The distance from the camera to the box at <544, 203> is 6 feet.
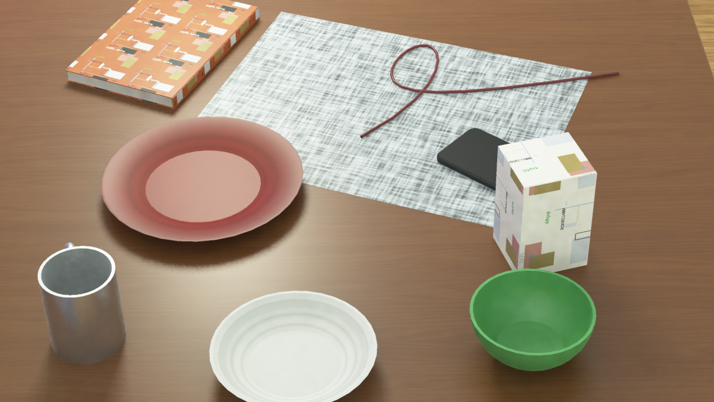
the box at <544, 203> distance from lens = 6 feet
